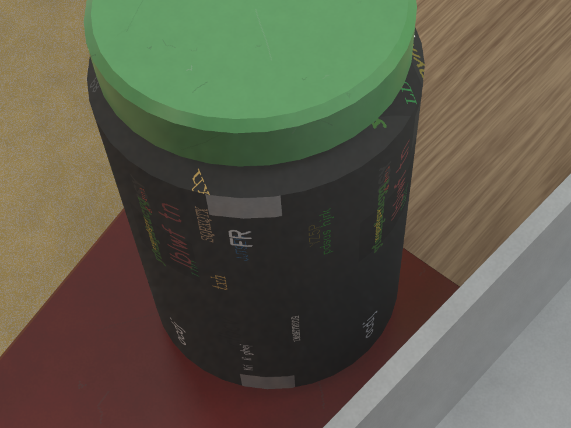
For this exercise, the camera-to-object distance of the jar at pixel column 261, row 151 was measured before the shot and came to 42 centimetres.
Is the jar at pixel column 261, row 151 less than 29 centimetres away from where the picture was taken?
No.
